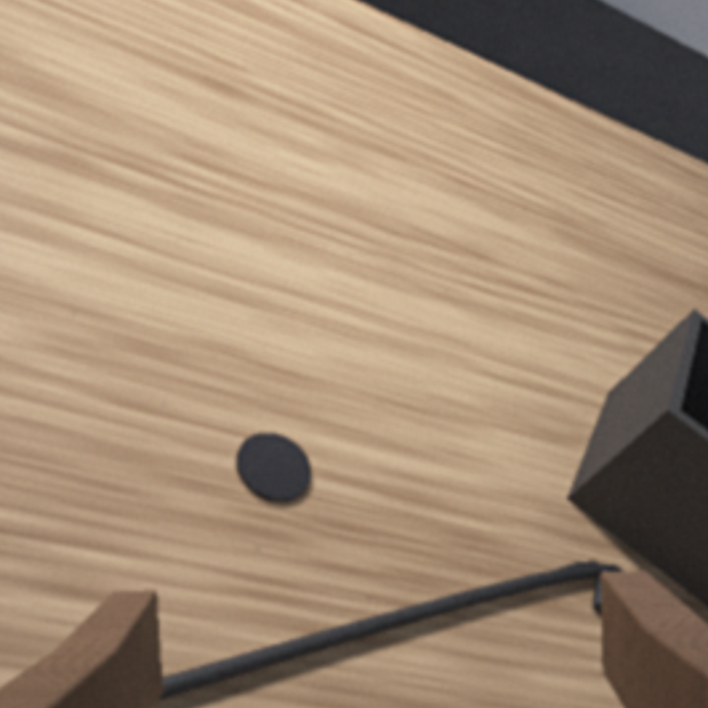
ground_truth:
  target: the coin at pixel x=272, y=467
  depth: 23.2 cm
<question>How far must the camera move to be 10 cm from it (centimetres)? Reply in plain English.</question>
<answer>Going by the figure you gave, it's 13.2 cm.</answer>
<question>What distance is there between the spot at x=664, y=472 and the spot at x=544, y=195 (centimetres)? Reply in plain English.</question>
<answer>I get 24 cm.</answer>
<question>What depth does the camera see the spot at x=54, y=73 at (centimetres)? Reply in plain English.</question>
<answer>Depth: 32.3 cm.</answer>
